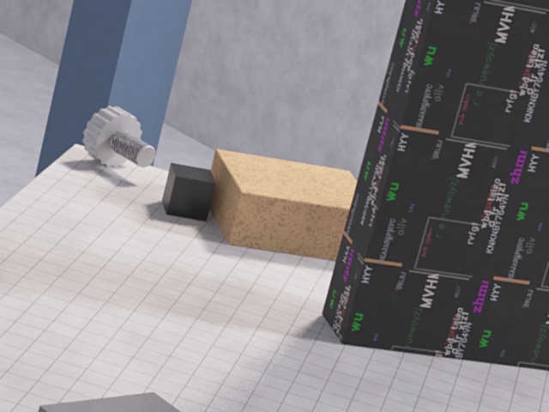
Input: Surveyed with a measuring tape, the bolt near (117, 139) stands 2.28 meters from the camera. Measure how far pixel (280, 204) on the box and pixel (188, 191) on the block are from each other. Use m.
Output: 0.1
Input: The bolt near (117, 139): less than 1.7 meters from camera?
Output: No
